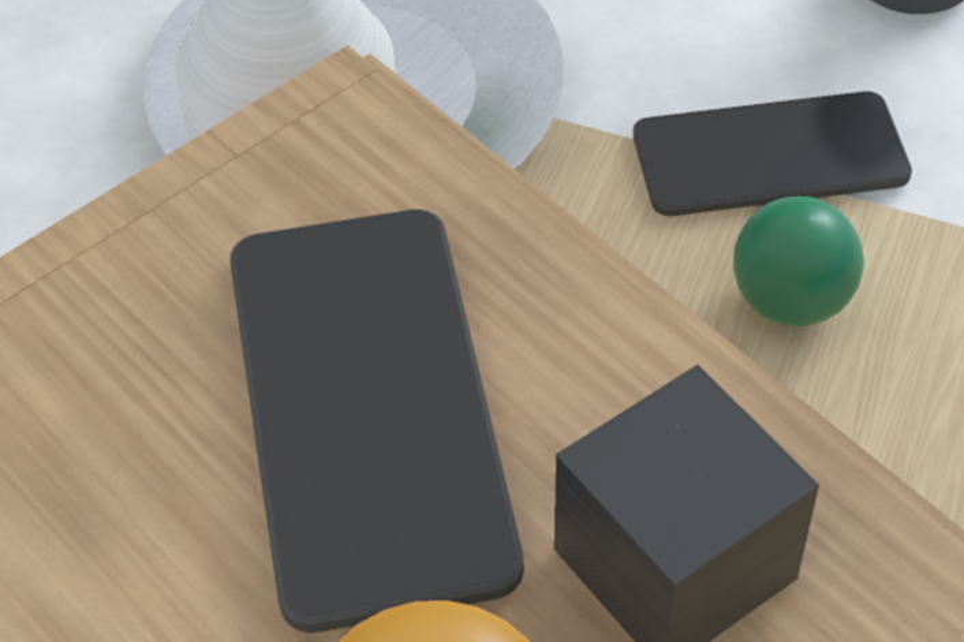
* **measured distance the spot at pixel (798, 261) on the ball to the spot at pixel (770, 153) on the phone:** 13 cm
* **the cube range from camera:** 47.2 cm
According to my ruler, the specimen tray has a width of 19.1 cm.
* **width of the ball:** 6.5 cm
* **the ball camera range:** 89.7 cm
